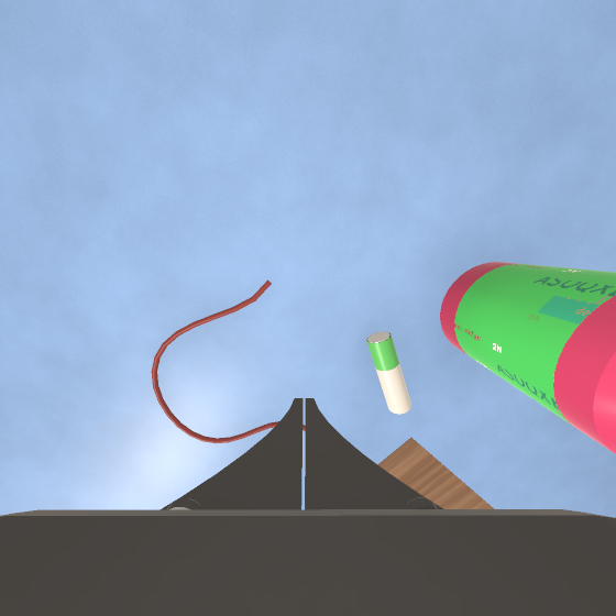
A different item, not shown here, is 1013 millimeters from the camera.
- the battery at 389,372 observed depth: 142 millimeters
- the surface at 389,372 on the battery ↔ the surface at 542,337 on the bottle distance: 71 millimeters
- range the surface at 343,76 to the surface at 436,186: 70 millimeters
